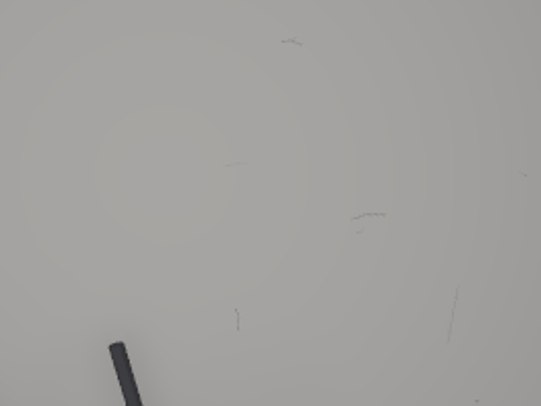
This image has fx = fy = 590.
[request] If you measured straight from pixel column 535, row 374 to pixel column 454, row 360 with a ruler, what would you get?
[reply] around 3.1 cm
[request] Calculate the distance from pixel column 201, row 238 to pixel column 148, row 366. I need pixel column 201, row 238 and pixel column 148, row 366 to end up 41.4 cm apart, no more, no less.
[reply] around 3.5 cm
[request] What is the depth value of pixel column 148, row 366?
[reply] around 14.1 cm
